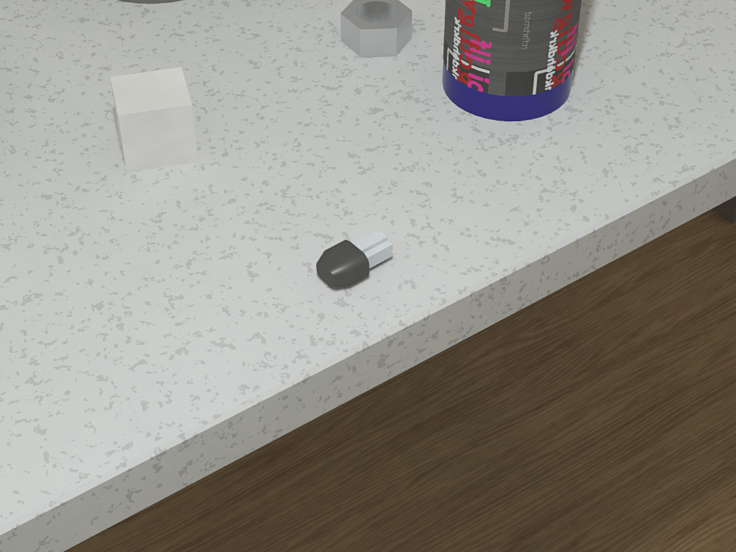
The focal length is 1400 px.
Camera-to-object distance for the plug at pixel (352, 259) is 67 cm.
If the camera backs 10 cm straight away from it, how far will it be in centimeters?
77
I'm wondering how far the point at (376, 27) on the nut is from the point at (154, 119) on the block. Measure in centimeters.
15.8
